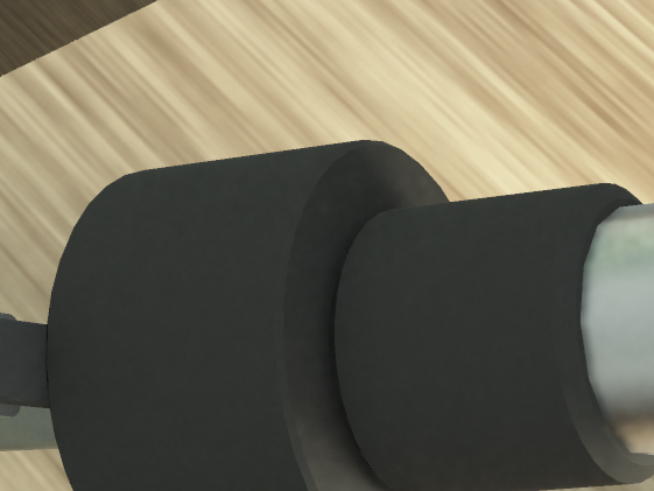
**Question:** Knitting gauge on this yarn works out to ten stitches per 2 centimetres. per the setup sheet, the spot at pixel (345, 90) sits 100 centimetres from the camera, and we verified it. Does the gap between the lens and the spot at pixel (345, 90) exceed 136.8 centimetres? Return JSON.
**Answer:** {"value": false}

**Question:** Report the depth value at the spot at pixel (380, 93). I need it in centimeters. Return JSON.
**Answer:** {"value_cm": 99.9}

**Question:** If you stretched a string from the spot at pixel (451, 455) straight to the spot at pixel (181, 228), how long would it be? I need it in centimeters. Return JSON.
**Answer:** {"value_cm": 6.4}

